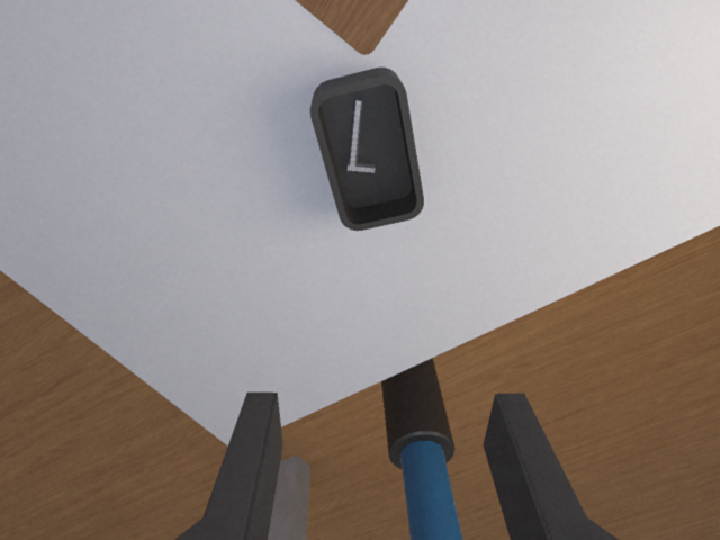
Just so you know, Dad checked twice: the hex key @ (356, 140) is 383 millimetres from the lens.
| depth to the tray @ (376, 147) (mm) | 395 |
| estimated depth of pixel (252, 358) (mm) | 528 |
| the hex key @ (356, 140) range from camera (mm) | 383 |
